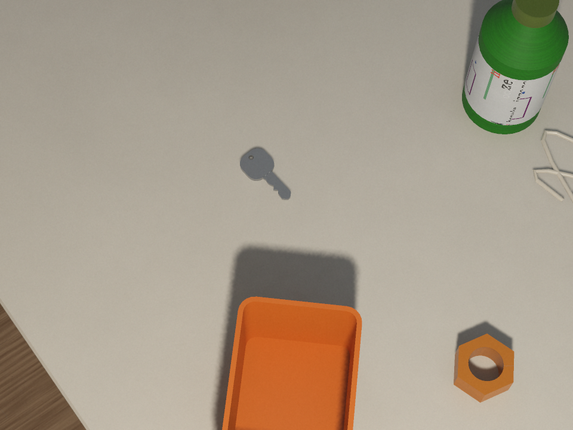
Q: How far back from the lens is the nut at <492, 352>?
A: 81.9 centimetres from the camera.
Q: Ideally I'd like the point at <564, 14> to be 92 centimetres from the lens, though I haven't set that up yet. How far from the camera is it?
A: Looks like 94.9 centimetres.
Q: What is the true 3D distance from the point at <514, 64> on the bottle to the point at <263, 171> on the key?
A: The distance is about 20.3 centimetres.
